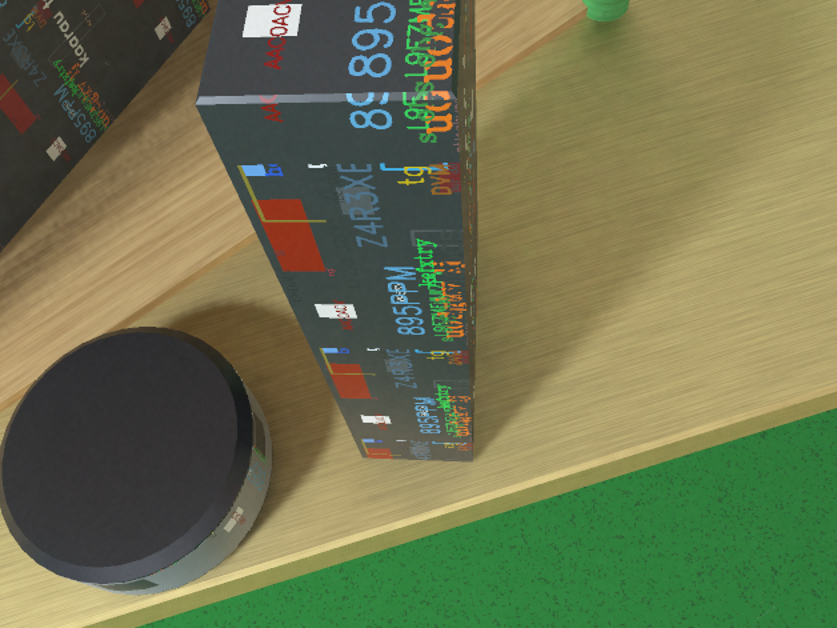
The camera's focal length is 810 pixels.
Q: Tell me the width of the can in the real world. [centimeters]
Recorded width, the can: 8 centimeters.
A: 8 cm
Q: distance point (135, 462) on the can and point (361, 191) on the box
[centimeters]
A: 15 cm
